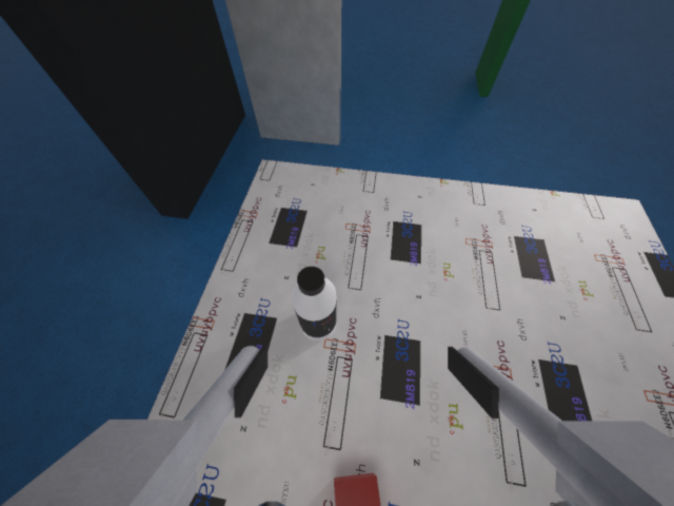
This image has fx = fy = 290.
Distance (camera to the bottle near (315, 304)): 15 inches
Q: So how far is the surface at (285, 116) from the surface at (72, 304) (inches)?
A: Taking depth into account, the surface at (285, 116) and the surface at (72, 304) are 59 inches apart.
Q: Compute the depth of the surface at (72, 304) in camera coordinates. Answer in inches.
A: The camera sees the surface at (72, 304) at a depth of 52.9 inches.
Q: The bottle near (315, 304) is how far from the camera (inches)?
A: Along the camera's viewing axis, the bottle near (315, 304) is 15 inches out.
